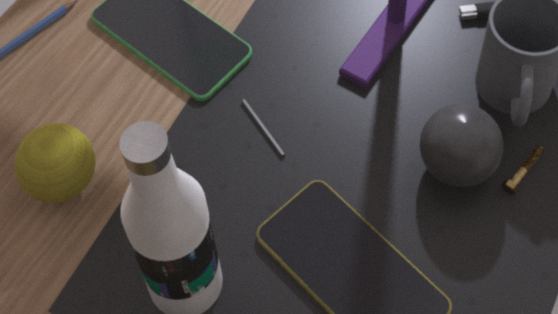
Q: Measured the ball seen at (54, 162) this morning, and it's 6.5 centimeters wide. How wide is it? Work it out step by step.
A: Physical size ≈ 6.5 cm (as stated)
So the width is 6.5 cm.
